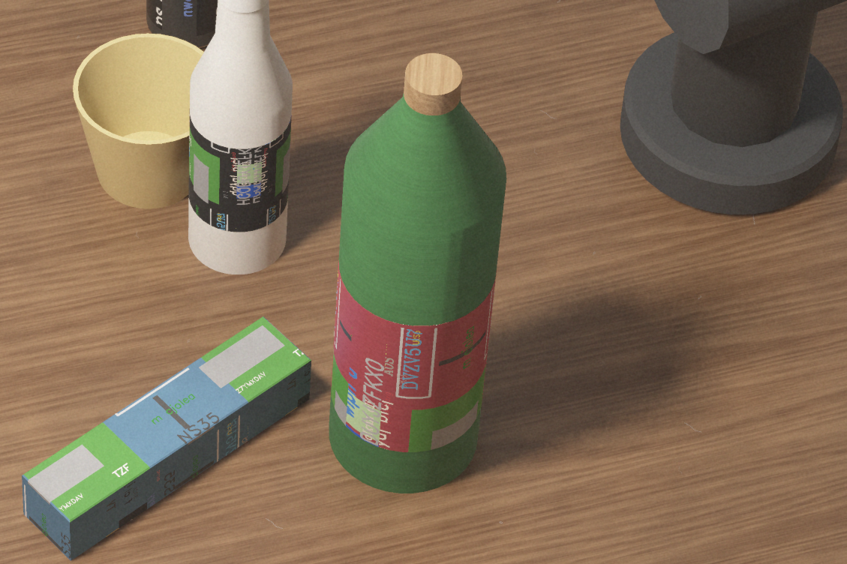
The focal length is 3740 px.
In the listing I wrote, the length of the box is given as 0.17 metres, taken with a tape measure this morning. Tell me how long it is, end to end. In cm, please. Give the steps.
True span = 17.0 cm (from the question)
There's nothing to calculate: the length is 17.0 cm.
